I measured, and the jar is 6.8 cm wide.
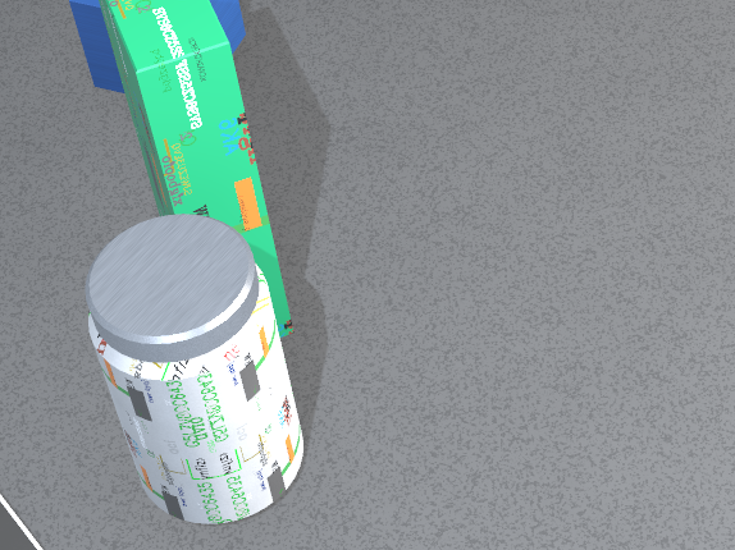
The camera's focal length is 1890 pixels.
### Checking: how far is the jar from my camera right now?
70.7 cm

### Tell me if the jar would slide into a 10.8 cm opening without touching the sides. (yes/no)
yes

